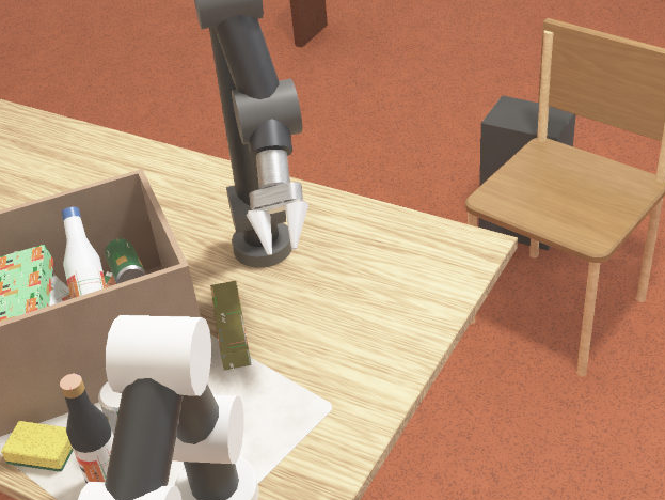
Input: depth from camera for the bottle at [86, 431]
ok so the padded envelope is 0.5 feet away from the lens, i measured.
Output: 4.5 feet
